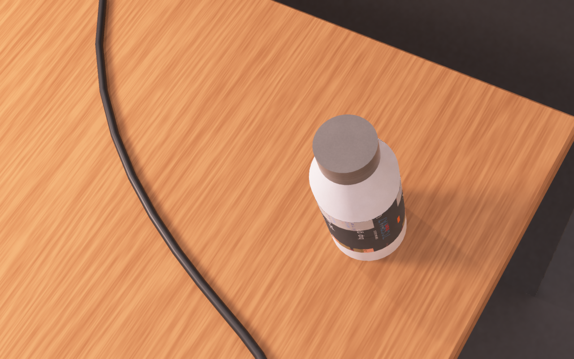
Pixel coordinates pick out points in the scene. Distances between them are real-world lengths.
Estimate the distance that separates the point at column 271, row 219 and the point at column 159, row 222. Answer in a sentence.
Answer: Taking depth into account, the point at column 271, row 219 and the point at column 159, row 222 are 2.8 inches apart.
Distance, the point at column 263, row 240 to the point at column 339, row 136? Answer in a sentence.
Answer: The segment joining the point at column 263, row 240 and the point at column 339, row 136 has a length of 4.7 inches.
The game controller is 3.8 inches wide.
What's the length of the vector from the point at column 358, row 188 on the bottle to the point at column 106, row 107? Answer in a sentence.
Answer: The straight-line distance between the point at column 358, row 188 on the bottle and the point at column 106, row 107 is 9 inches.
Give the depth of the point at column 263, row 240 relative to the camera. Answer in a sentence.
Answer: In camera coordinates, the point at column 263, row 240 has a depth of 15.9 inches.
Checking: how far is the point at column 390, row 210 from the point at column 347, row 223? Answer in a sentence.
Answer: Taking depth into account, the point at column 390, row 210 and the point at column 347, row 223 are 0.9 inches apart.
